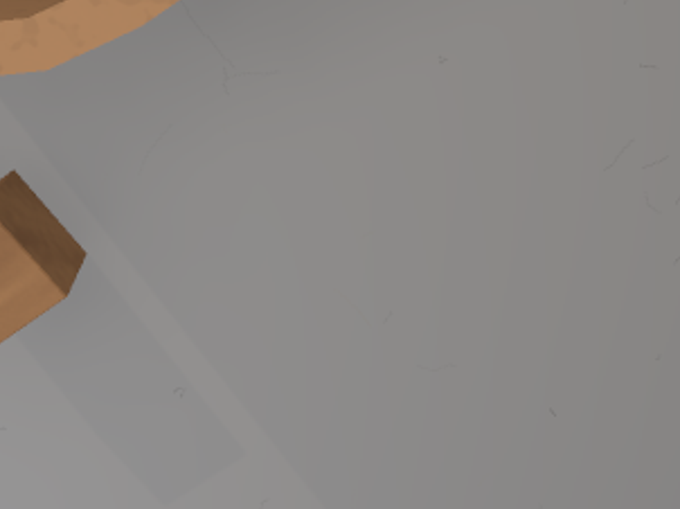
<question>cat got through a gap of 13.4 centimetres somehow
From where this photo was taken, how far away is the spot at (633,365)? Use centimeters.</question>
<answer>21.4 centimetres</answer>
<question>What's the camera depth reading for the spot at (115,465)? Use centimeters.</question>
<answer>21.4 centimetres</answer>
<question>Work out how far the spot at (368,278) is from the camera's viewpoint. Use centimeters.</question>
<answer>20.2 centimetres</answer>
